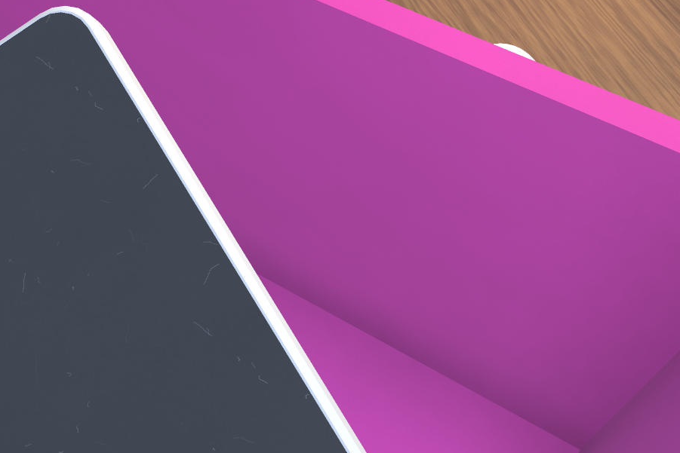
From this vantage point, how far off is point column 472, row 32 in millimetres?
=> Point column 472, row 32 has a depth from the camera of 392 mm.
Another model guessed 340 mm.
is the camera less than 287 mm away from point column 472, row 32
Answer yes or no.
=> no
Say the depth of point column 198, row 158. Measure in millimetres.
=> In camera coordinates, point column 198, row 158 has a depth of 261 mm.
